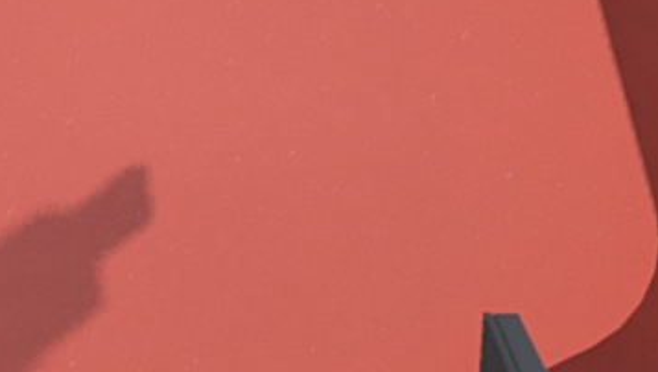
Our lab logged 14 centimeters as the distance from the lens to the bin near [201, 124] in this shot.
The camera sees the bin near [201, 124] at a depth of 14 centimeters.
